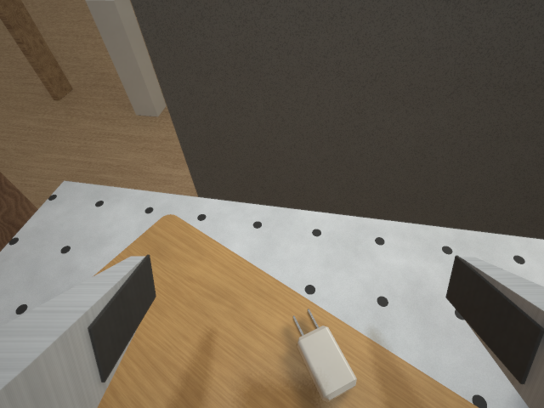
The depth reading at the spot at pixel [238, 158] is 25.6 inches.
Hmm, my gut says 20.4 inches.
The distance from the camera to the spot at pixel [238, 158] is 25.6 inches.
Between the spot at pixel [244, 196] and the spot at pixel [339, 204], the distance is 9.2 inches.
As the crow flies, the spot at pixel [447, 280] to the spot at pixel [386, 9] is 13.8 inches.
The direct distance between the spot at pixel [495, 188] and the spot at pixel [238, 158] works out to 20.3 inches.
